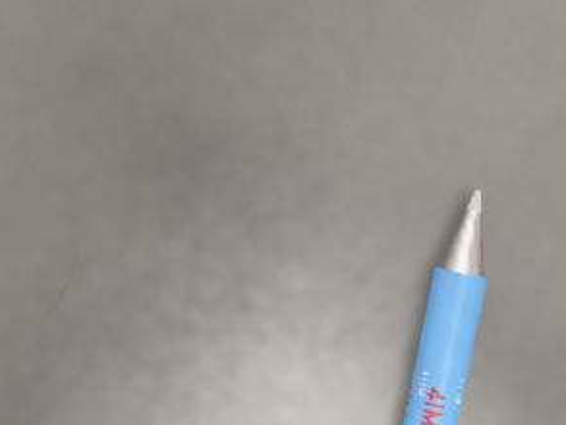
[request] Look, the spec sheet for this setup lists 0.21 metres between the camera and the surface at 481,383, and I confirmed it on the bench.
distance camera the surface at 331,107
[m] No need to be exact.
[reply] Approximately 0.21 metres.
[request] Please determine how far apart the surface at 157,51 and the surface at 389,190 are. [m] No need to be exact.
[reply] Approximately 0.06 metres.
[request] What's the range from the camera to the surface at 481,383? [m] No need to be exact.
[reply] 0.21 metres.
